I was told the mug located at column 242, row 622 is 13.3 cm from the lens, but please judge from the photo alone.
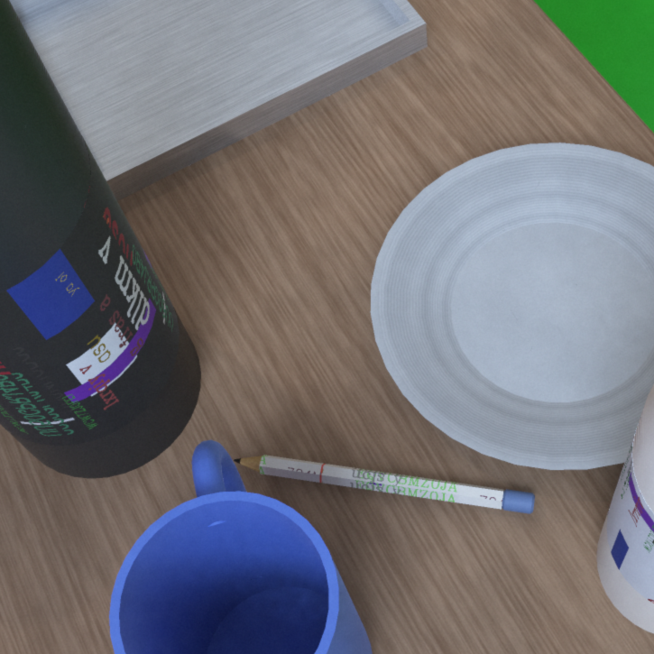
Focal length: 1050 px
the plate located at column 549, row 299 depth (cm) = 47.5
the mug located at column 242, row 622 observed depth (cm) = 42.5
